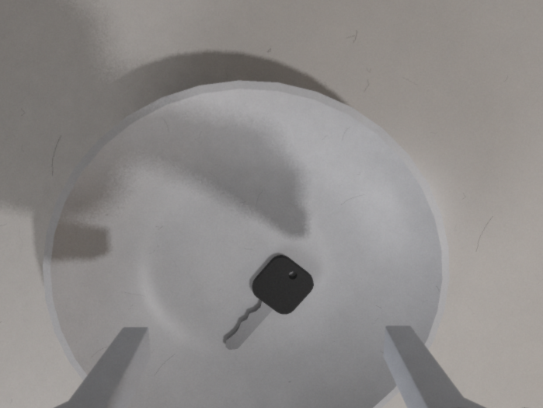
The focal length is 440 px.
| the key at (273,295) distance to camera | 8.3 in |
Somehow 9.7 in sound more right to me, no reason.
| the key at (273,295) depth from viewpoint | 8.3 in |
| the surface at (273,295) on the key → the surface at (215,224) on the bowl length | 1.7 in |
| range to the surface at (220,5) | 7.3 in |
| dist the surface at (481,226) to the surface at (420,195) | 2.3 in |
